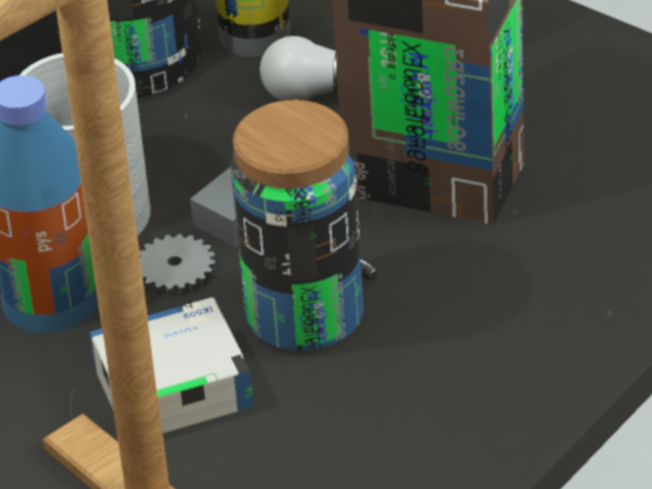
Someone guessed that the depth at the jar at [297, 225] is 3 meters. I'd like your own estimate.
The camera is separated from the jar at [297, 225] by 1.7 meters.
